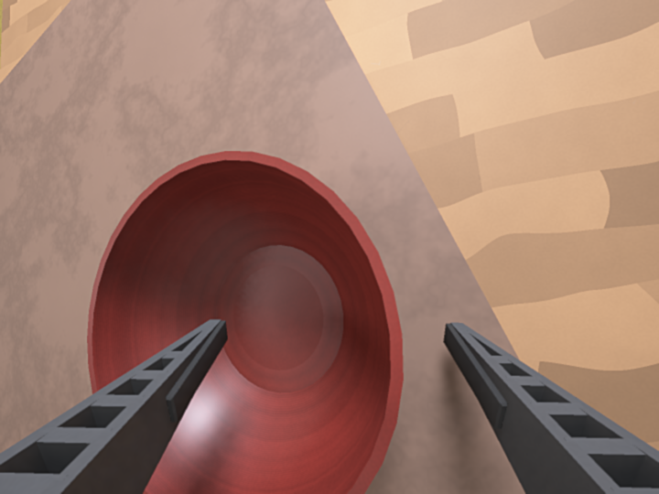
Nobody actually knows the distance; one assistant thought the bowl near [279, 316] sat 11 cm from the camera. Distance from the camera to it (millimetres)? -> Approximately 126 millimeters.
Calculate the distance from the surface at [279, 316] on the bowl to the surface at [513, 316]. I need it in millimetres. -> Approximately 92 millimeters.
